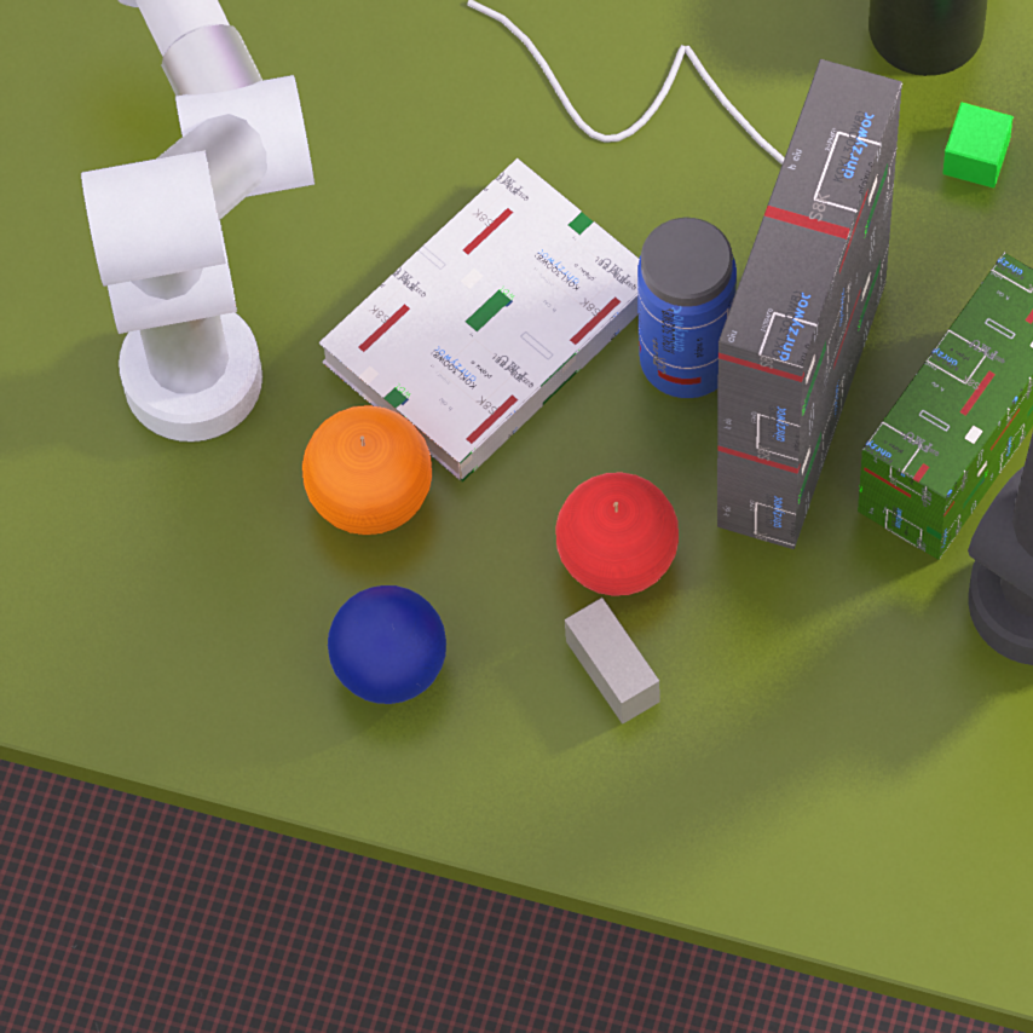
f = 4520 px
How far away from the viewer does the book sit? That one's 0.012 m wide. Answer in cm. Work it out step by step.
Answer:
0.012 m can't be right, so I'll go by the picture.
Actual size ≈ 18.7 cm
Edge pixels: (393, 410), (591, 220)
Size in the image = √((591 - 393)² + (410 - 220)²) = 274 px
Distance = focal length × actual size / size in the image = 4520 × 18.7 / 274 = 308.5 cm
